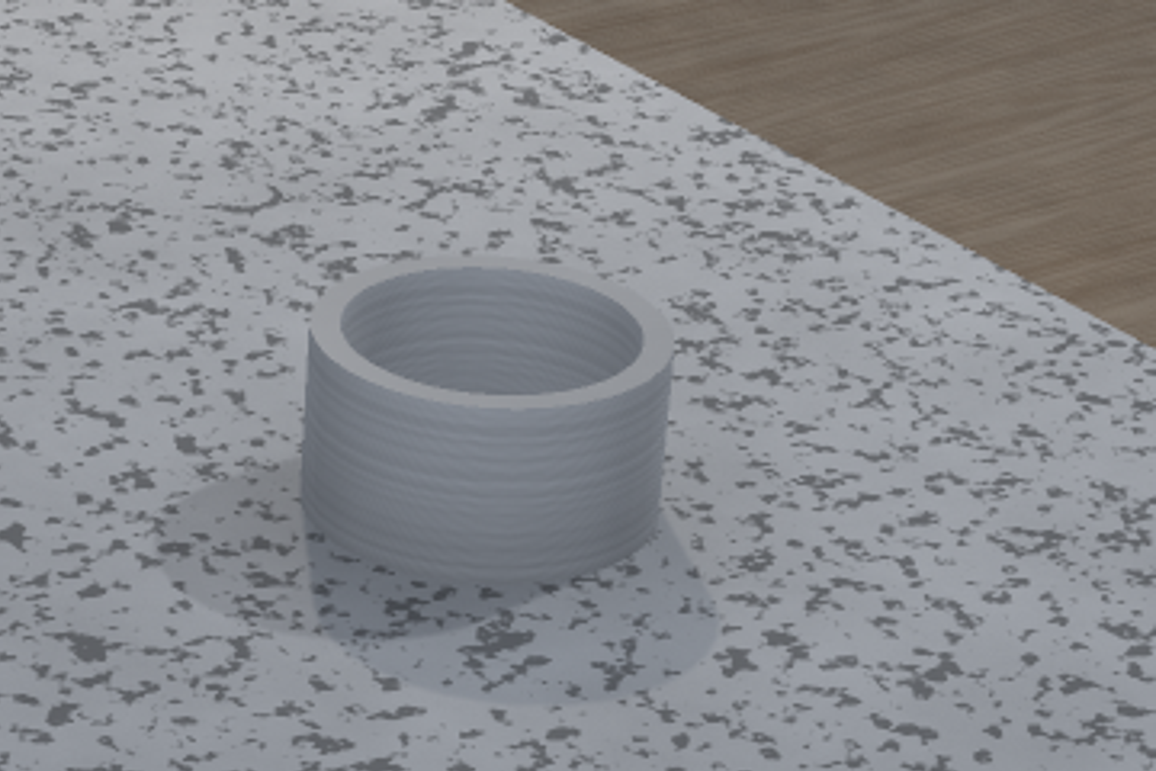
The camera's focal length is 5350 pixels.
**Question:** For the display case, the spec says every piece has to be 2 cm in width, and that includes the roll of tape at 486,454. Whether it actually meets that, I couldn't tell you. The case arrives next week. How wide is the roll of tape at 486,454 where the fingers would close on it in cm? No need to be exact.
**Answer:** 9 cm

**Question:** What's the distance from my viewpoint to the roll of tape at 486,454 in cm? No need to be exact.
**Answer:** 130 cm

